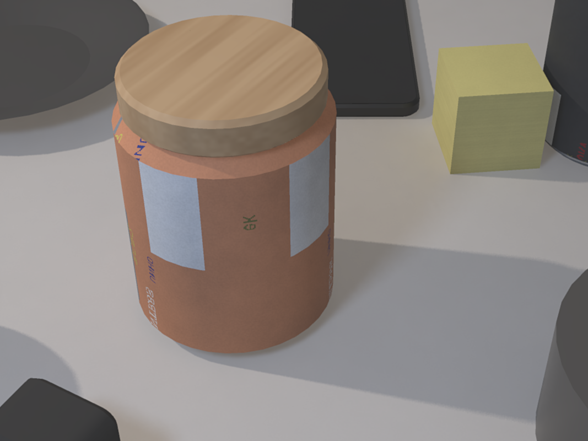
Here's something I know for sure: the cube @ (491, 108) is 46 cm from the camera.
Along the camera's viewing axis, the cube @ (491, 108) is 46 cm out.
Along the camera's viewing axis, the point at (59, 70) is 55 cm out.
